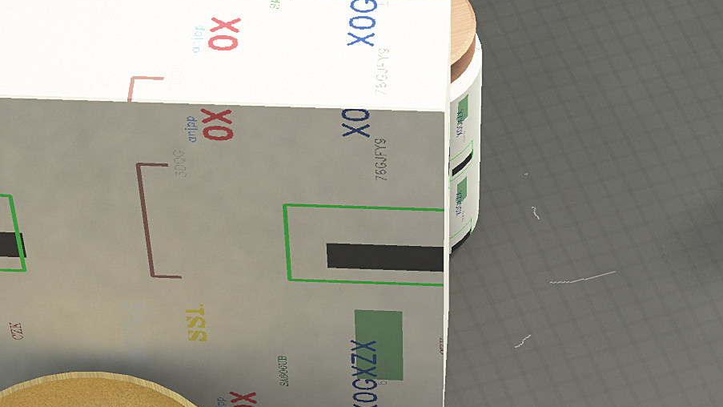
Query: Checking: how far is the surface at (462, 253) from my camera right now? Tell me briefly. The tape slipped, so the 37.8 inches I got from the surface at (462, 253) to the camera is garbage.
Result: It's roughly 44.8 inches from the lens.
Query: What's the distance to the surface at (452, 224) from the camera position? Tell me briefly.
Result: Roughly 44 inches from the viewpoint.
